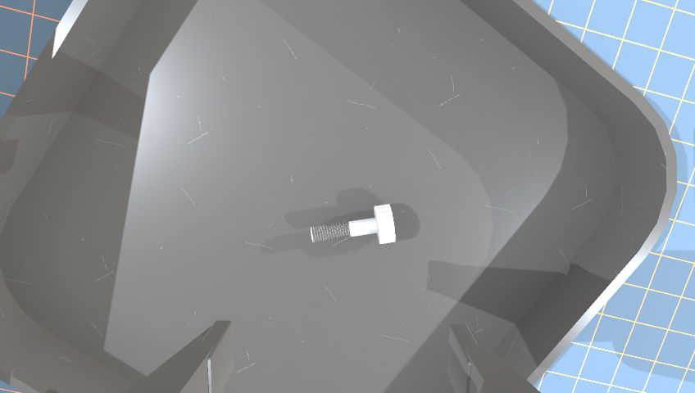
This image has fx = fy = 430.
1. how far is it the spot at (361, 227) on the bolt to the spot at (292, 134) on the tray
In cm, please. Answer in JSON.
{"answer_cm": 5.8}
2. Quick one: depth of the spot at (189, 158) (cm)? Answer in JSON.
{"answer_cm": 21.4}
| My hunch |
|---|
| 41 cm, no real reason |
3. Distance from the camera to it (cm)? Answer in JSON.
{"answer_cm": 21.4}
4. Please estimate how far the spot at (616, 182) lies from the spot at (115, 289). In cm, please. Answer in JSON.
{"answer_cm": 26.8}
